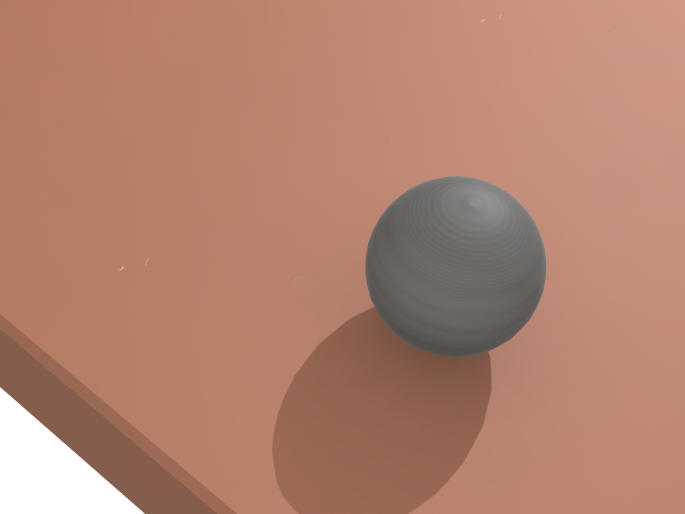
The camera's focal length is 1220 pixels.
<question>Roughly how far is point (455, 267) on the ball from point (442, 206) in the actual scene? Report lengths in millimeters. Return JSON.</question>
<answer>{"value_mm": 15}</answer>
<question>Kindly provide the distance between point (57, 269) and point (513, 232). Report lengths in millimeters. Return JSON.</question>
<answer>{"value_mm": 112}</answer>
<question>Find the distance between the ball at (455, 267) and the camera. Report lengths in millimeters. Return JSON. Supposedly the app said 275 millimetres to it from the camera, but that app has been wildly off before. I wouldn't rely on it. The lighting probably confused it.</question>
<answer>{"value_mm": 268}</answer>
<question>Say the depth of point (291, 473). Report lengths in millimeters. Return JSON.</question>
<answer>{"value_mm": 271}</answer>
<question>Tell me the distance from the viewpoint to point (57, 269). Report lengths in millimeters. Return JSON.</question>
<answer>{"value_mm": 302}</answer>
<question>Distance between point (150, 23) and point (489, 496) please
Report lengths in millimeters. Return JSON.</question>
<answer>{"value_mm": 182}</answer>
